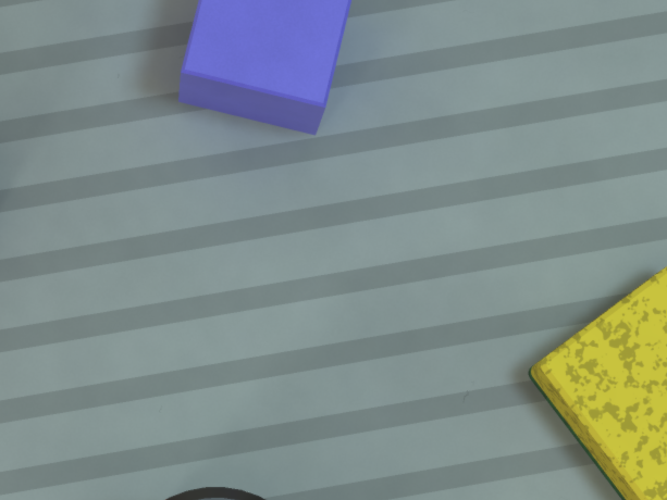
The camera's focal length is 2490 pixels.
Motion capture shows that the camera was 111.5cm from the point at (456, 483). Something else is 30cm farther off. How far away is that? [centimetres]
141.5
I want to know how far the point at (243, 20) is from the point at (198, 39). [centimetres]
2.1
